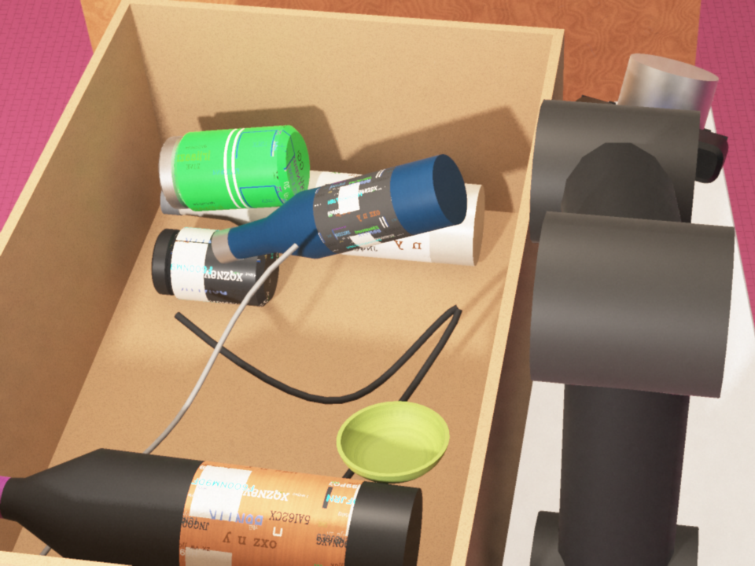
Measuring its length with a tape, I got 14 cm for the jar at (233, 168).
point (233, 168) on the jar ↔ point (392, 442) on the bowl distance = 36.4 cm
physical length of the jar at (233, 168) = 14 cm
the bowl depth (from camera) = 122.5 cm
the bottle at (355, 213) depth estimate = 136.8 cm
